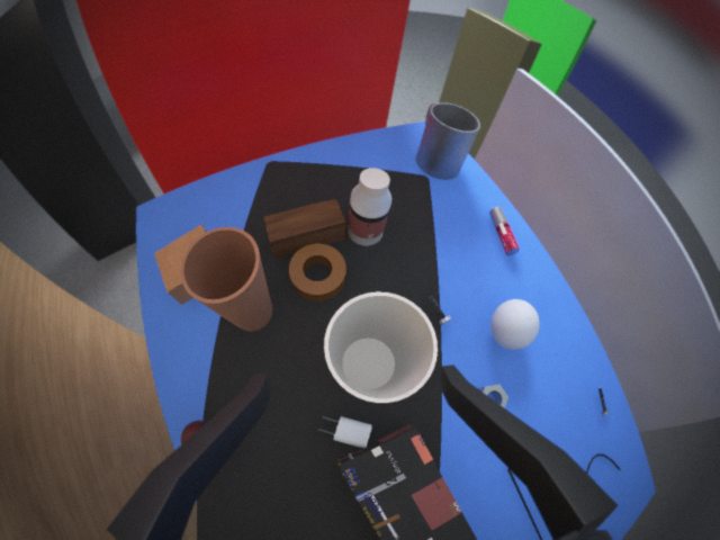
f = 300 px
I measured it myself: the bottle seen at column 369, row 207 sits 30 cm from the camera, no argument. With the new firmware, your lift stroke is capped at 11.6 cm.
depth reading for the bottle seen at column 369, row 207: 30 cm
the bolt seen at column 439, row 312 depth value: 32 cm
